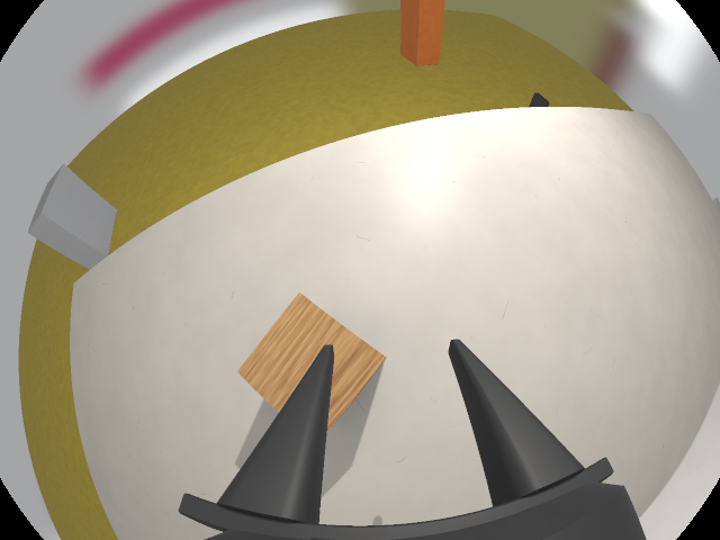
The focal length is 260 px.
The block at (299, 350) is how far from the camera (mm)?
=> 123
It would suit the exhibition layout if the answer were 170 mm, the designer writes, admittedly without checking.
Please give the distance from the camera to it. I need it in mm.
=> 123
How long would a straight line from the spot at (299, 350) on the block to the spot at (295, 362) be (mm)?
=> 7
